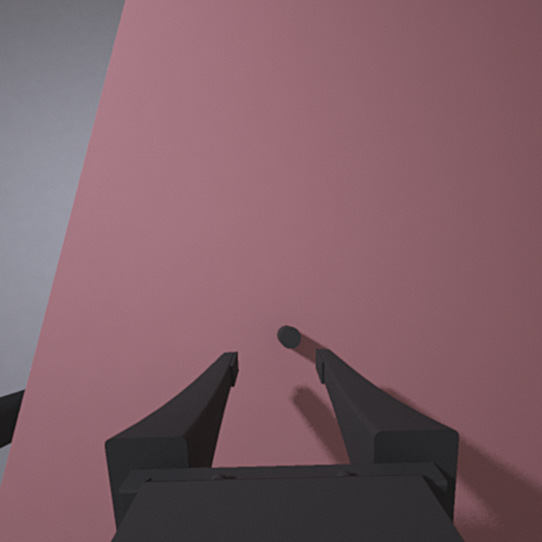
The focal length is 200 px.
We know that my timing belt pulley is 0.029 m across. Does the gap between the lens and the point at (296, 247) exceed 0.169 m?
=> yep
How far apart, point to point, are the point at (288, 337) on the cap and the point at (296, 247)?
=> 0.086 m
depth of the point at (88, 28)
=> 1.263 m
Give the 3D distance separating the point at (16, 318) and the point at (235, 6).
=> 1.339 m
